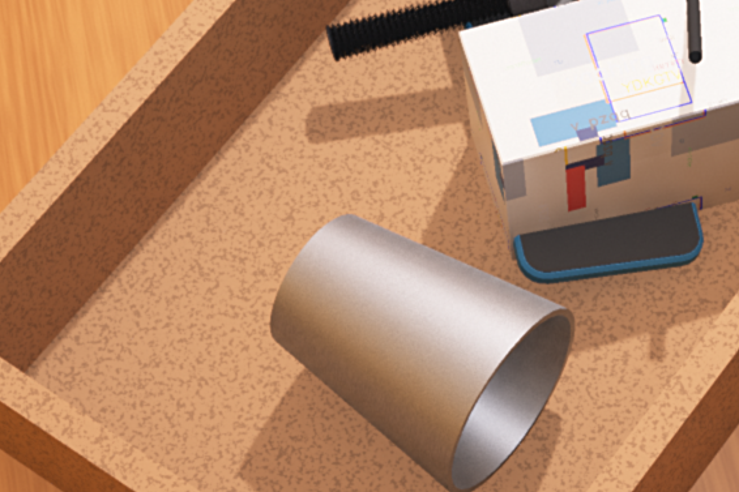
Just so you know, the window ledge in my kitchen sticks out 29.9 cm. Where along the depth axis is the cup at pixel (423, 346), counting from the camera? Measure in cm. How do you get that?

True size ≈ 6.9 cm
Endpoints: (373, 425), (455, 260)
Apparent size = sqrt((455 - 373)^2 + (425 - 260)^2) = 184 px
Focal length ≈ 2330 px
Depth = focal length * true size / apparent size = 2330 * 6.9 / 184 = 87.4 cm
